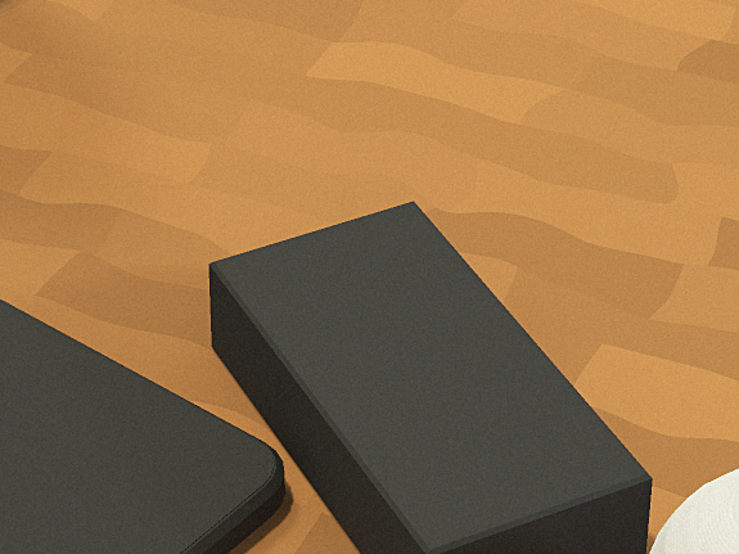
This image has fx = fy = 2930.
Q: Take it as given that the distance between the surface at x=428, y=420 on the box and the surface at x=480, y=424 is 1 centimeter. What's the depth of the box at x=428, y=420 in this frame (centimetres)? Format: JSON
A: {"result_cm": 57}
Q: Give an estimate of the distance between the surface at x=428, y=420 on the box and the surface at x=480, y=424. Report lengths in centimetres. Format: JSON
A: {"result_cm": 1}
